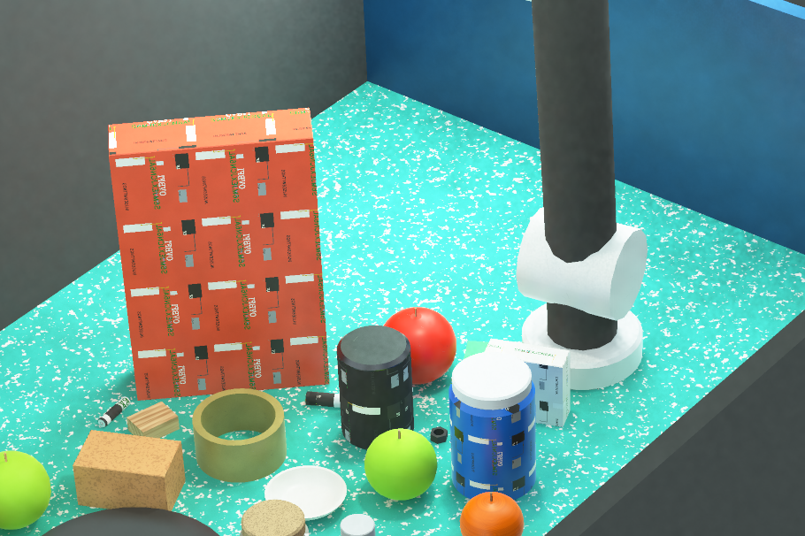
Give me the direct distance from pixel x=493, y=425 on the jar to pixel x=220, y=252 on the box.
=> approx 0.3 meters
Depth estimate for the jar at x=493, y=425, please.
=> The camera is 2.8 meters from the jar at x=493, y=425.
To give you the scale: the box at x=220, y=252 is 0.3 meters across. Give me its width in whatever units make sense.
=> From what you told me, 0.3 meters.
